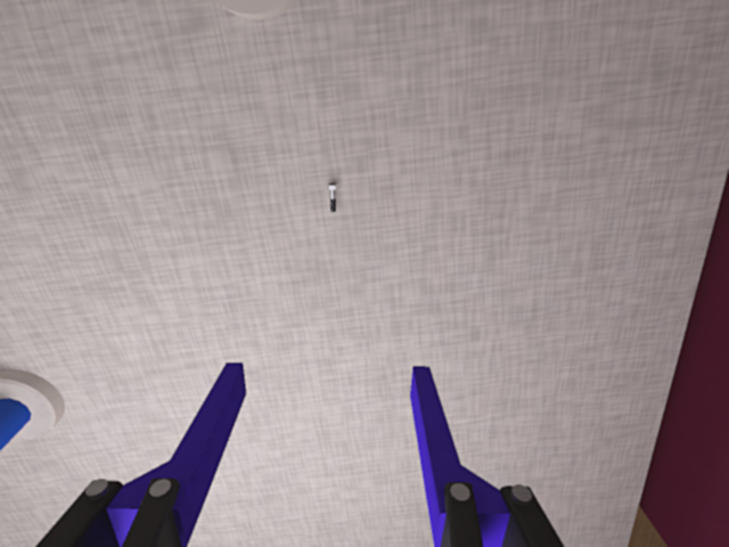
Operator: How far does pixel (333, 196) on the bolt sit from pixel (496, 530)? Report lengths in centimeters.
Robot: 31.9
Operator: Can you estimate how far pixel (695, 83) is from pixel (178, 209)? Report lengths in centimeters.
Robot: 48.8
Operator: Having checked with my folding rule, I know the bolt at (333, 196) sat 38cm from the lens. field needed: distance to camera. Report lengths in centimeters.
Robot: 38
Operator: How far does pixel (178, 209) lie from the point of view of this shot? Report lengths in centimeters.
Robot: 38.8
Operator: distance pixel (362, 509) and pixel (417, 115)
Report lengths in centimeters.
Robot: 53.5
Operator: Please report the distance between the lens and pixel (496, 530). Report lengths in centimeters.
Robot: 9.8
